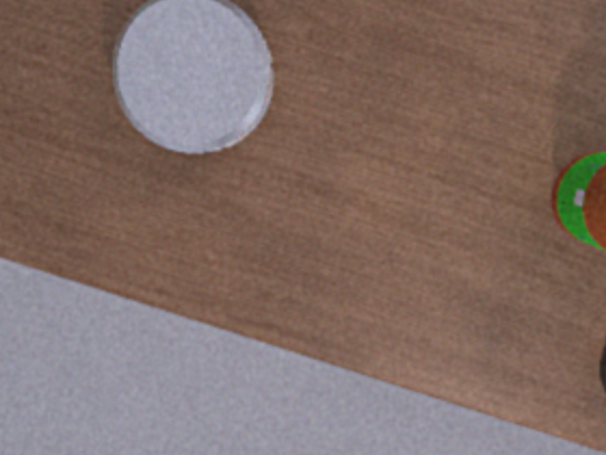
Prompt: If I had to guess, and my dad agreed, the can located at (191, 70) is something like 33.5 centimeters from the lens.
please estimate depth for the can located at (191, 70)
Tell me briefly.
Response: 44.9 centimeters.

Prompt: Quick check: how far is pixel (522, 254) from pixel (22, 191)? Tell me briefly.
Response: I get 29.9 centimeters.

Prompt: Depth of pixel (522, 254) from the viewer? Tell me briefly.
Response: The depth is 48.1 centimeters.

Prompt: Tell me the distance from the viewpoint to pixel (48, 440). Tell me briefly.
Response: Somewhere near 124.2 centimeters.

